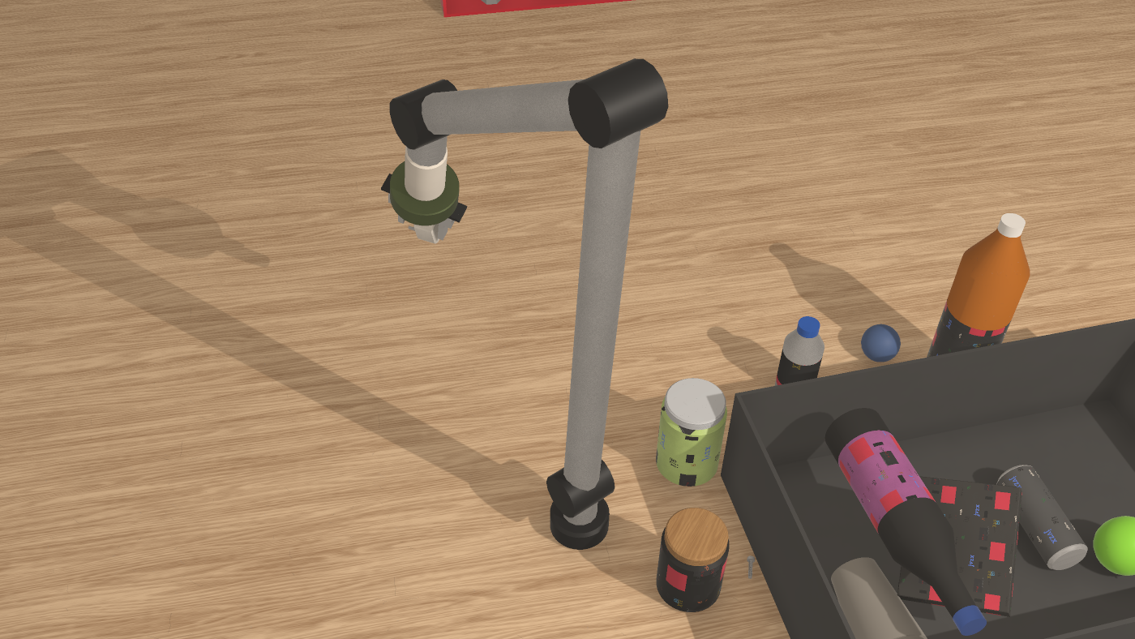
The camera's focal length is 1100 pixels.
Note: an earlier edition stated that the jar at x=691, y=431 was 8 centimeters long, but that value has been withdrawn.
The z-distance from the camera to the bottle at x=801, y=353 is 153 centimeters.
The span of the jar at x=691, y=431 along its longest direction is 15 centimeters.
